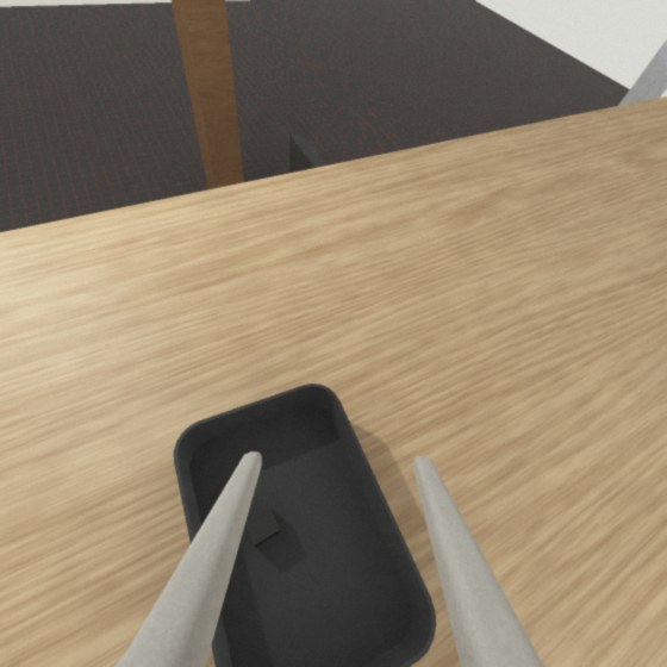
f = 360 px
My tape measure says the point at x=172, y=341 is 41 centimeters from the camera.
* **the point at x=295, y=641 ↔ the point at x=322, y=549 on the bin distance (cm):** 6.4
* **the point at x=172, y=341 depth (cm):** 41
